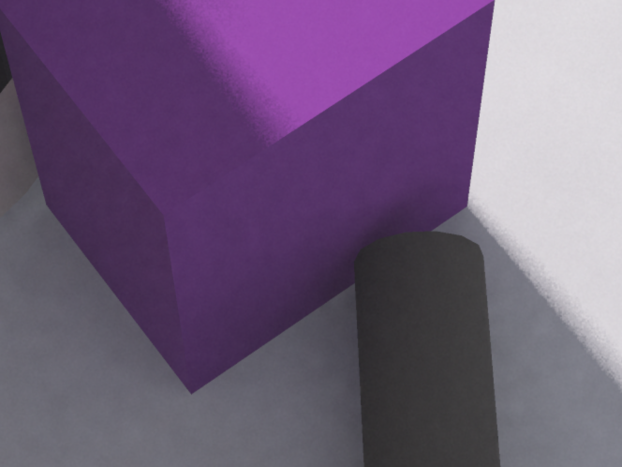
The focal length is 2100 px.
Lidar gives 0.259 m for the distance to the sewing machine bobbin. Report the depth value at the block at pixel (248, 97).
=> Around 0.345 m
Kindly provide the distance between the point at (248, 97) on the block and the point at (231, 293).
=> Around 0.048 m
